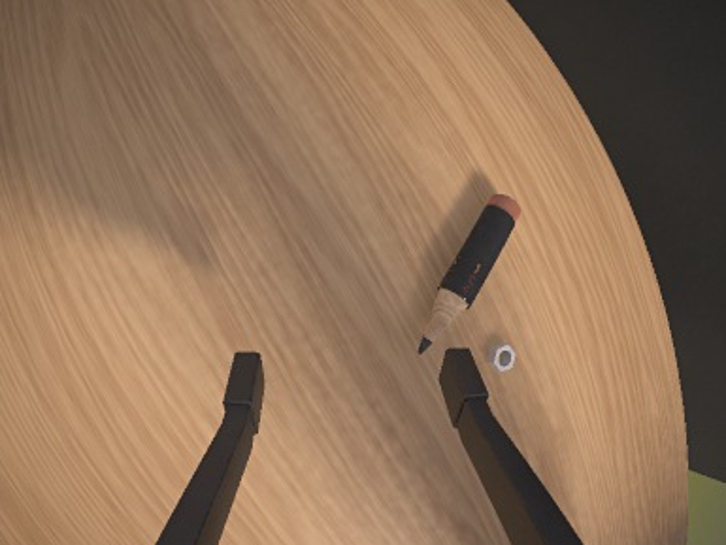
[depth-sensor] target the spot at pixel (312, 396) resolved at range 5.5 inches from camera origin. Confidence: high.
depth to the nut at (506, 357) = 6.3 inches.
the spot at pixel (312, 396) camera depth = 5.5 inches.
